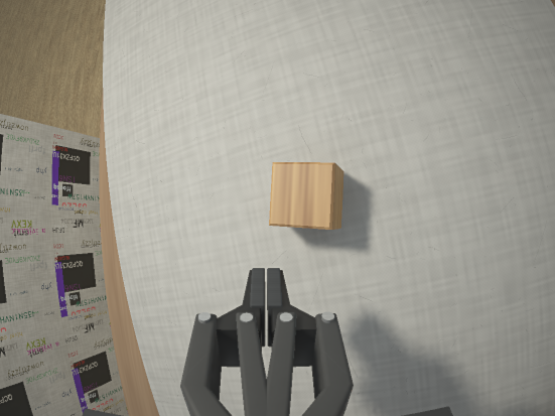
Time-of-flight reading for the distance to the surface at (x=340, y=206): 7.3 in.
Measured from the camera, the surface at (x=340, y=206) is 7.3 in away.
